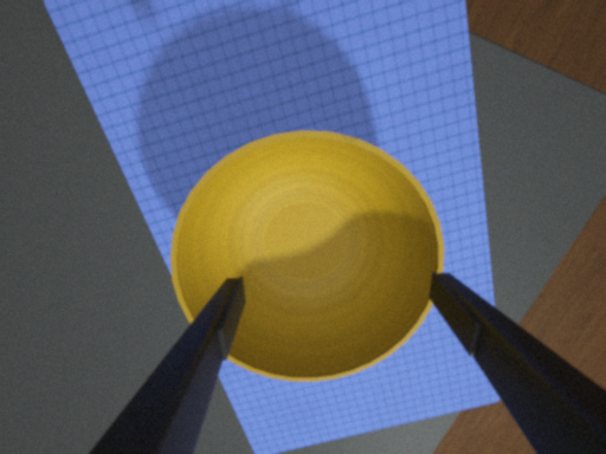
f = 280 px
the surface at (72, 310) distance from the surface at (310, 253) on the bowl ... 18.4 centimetres
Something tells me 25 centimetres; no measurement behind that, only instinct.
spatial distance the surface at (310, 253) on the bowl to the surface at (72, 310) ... 18.4 centimetres
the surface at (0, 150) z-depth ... 17.9 centimetres
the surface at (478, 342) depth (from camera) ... 7.7 centimetres
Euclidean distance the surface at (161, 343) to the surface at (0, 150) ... 16.7 centimetres
